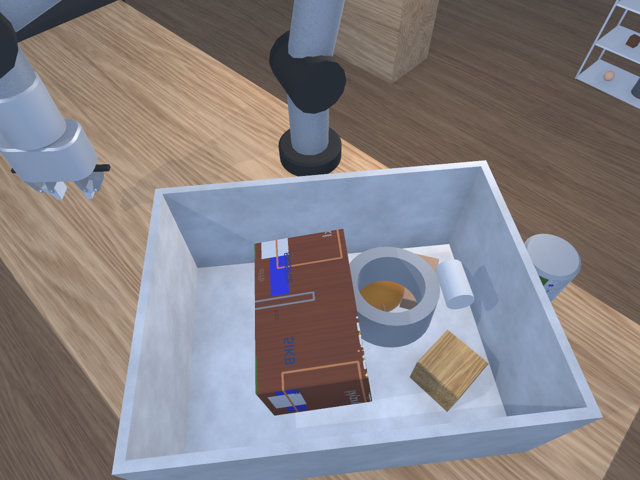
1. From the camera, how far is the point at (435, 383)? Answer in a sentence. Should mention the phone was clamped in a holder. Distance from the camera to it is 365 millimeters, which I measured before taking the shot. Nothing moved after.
The camera is separated from the point at (435, 383) by 365 millimeters.
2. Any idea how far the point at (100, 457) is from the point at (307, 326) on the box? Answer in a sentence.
The vector from the point at (307, 326) on the box to the point at (100, 457) has a length of 736 millimeters.
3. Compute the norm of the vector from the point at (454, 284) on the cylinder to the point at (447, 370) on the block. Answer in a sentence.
The point at (454, 284) on the cylinder and the point at (447, 370) on the block are 78 millimeters apart.
